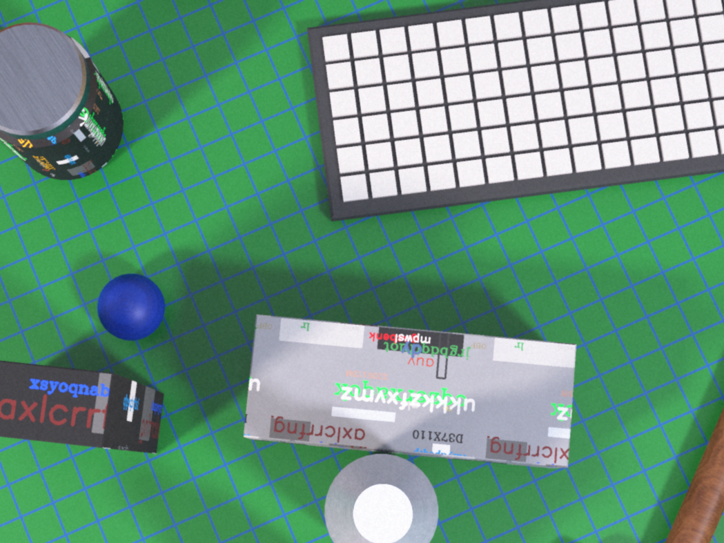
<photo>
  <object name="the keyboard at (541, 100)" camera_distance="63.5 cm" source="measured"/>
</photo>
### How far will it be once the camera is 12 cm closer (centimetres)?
51.5

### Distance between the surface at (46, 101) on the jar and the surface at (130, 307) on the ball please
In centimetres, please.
10.1

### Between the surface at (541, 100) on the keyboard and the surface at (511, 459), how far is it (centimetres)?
17.5

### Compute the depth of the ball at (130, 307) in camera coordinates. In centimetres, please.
60.2

